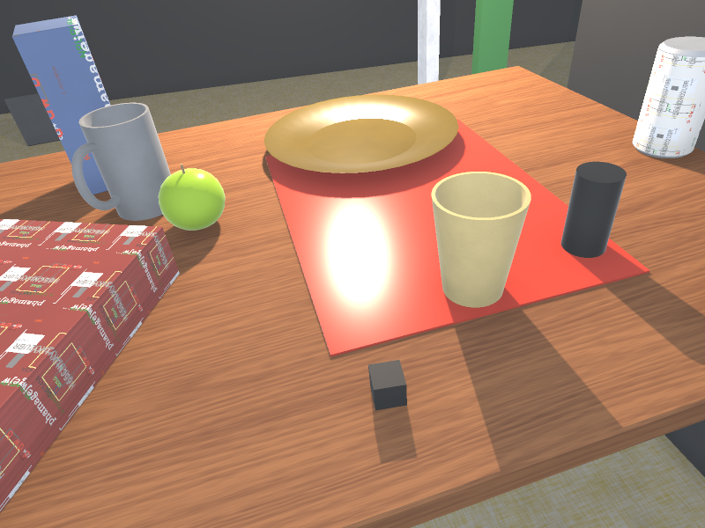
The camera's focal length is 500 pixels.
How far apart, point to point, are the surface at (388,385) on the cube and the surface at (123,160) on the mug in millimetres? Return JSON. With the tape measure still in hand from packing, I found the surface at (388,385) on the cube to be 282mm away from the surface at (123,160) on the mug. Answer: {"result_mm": 282}
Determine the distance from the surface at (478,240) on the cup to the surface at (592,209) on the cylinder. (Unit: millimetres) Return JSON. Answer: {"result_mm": 96}
